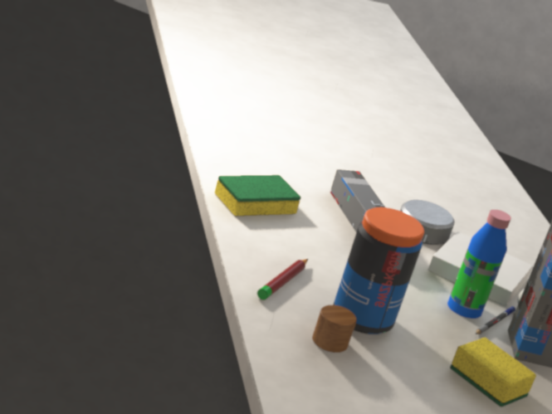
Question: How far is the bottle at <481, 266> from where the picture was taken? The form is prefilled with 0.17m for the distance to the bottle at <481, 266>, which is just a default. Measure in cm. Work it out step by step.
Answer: Real size ≈ 4.9 cm
Edges: (465, 257), (499, 270)
Size in pixels = sqrt((499 - 465)^2 + (270 - 257)^2) = 36 px
Focal length ≈ 1230 px
Distance = focal length * real size / size in pixels = 1230 * 4.9 / 36 = 167.4 cm
